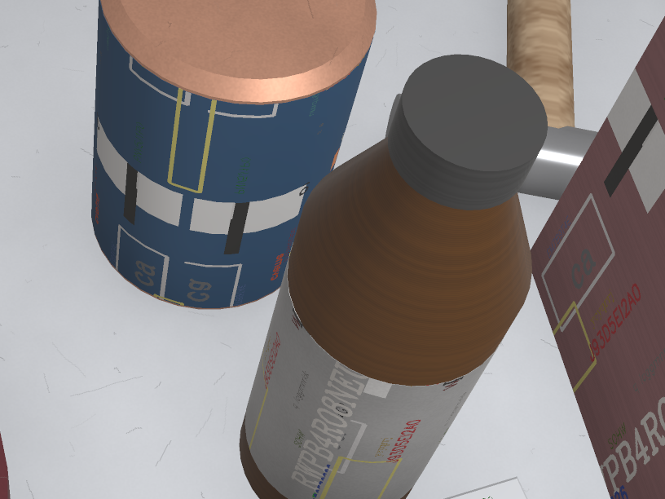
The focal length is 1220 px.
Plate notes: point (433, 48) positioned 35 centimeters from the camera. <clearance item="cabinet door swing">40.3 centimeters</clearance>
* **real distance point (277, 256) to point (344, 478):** 5.9 centimeters
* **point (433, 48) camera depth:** 35 centimeters
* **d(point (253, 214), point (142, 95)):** 3.8 centimeters
